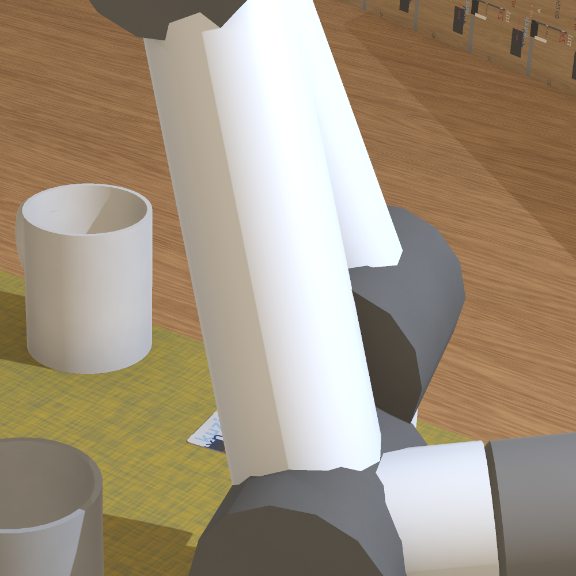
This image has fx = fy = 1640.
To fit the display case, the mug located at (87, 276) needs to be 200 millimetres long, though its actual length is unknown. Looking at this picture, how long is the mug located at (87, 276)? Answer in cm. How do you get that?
Distance ≈ 101.4 cm
Edge pixels: (83, 184), (83, 373)
Apparent size = 373 - 184 = 189 px
Actual size = distance · apparent size / focal length = 101.4 · 189 / 1640 = 11.7 cm
